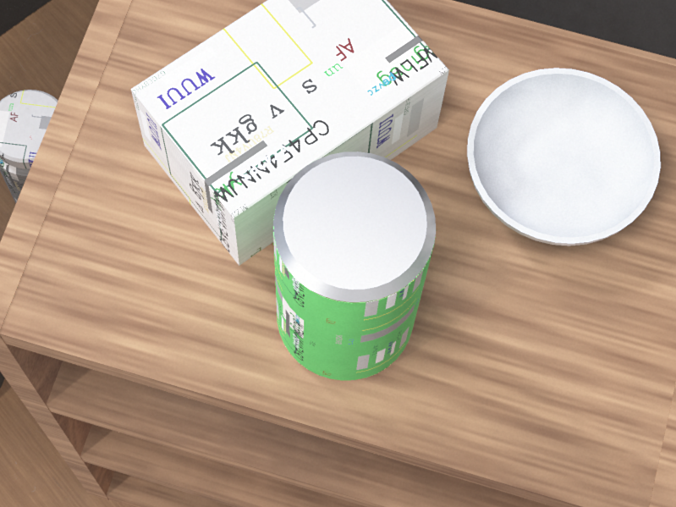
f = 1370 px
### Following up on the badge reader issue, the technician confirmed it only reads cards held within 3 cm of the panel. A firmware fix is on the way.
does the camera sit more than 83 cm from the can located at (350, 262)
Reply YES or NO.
NO

